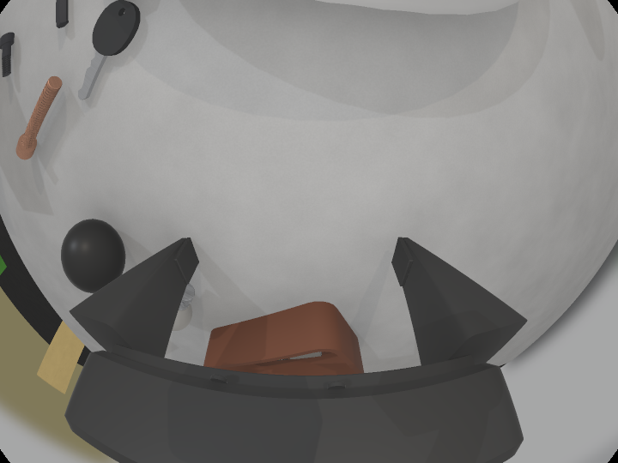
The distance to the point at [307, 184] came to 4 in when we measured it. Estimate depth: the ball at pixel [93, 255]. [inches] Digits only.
3.2
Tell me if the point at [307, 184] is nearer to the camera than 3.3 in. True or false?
false
